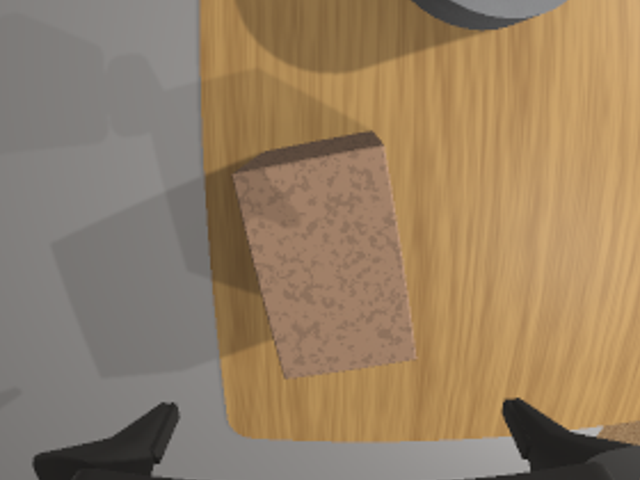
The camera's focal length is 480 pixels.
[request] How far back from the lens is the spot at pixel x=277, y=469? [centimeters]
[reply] Approx. 34 centimetres
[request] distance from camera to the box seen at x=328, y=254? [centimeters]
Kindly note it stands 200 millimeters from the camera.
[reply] 20 centimetres
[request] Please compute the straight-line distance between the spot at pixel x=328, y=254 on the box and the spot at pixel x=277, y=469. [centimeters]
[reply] Approx. 22.5 centimetres
